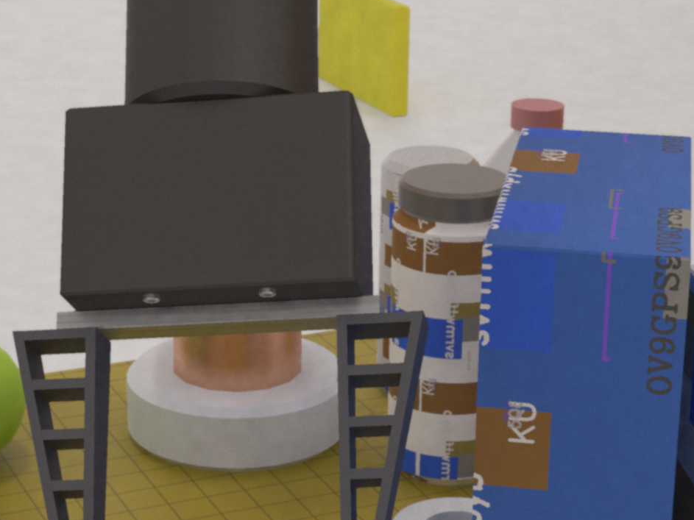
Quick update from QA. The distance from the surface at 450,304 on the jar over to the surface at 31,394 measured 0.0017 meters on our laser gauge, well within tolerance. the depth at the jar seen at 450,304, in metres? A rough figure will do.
0.91 meters or so.
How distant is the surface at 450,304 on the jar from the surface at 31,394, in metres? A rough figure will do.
It looks closer to 0.38 meters, so I'd double-check that 0.0017 meters.
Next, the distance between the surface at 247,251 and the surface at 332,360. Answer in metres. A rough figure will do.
I get 0.47 meters.
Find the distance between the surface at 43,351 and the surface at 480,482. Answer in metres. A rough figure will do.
It comes to 0.16 meters.
